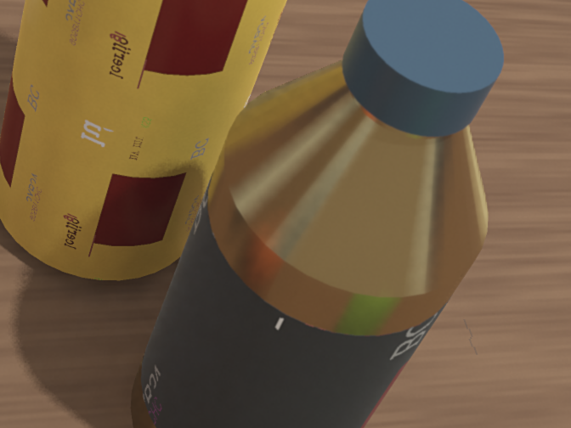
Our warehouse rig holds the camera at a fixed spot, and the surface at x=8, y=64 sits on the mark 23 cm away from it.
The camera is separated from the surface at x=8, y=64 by 23 cm.
